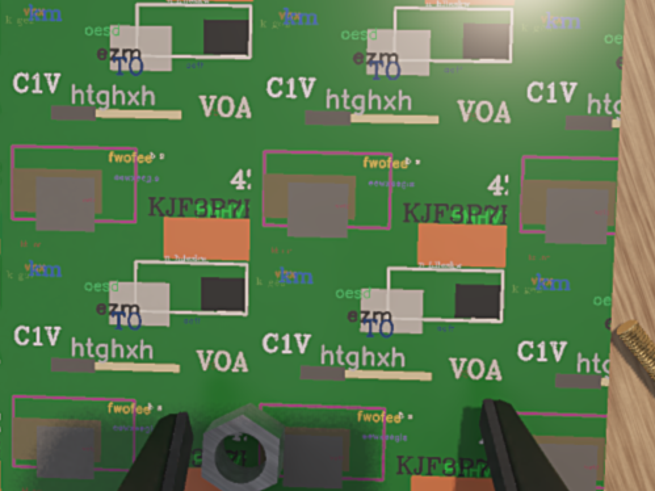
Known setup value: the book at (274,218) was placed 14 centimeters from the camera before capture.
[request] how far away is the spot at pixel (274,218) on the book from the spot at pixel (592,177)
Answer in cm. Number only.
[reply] 6.6
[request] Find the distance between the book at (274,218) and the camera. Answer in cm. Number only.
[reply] 14
